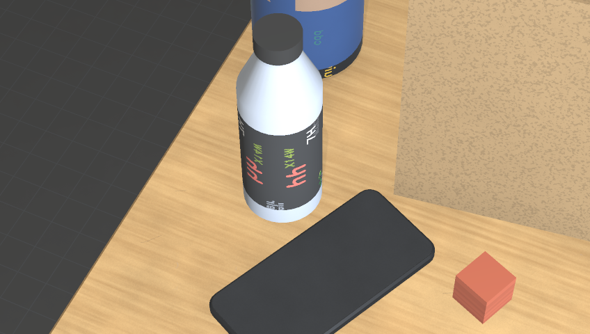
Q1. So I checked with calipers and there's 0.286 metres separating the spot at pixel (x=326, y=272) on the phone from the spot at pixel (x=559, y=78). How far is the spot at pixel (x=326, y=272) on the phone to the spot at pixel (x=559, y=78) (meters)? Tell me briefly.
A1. The answer is 0.286 metres.

